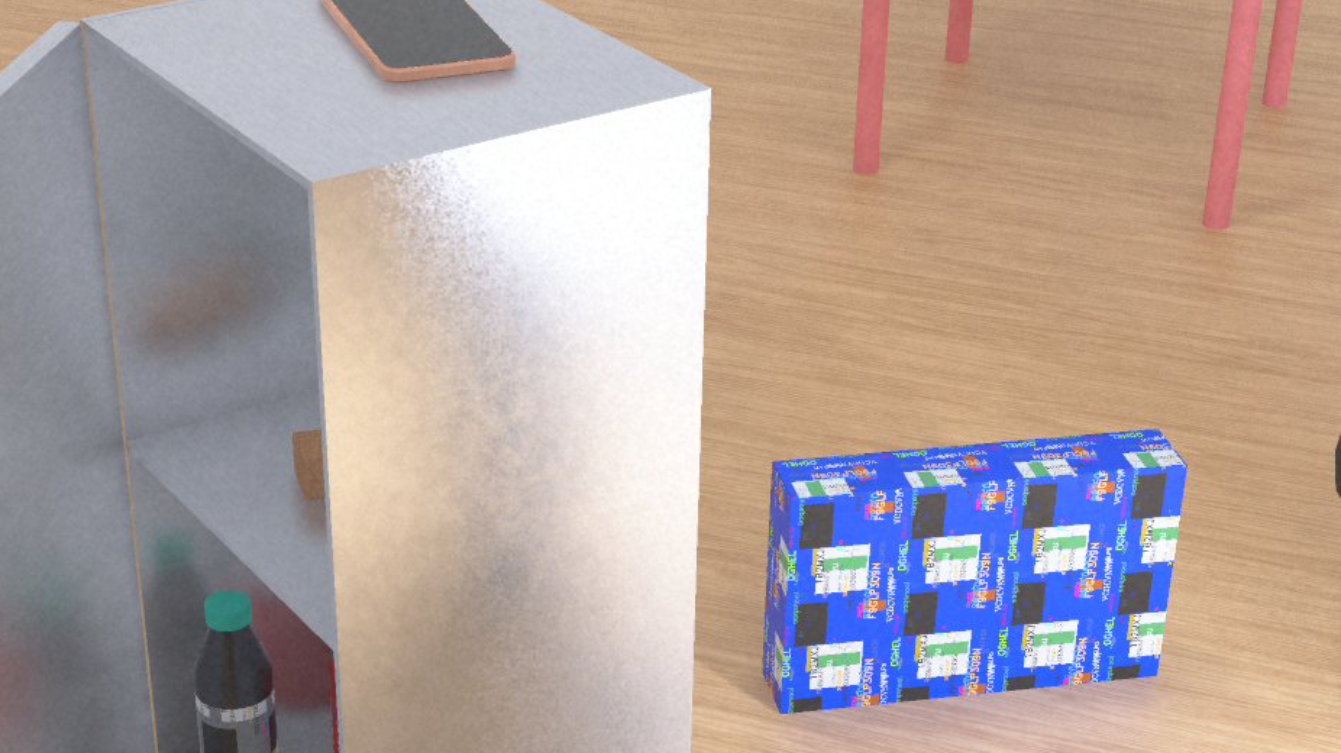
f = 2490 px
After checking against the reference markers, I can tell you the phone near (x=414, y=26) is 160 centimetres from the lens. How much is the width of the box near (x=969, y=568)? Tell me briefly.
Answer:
The box near (x=969, y=568) measures 22 centimetres across.
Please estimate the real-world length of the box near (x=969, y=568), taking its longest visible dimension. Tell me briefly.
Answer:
The overall length of the box near (x=969, y=568) works out to 34 centimetres.
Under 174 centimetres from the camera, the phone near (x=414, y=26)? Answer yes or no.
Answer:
yes
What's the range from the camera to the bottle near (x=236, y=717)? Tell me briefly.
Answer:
Relative to the camera, the bottle near (x=236, y=717) sits at a depth of 186 centimetres.
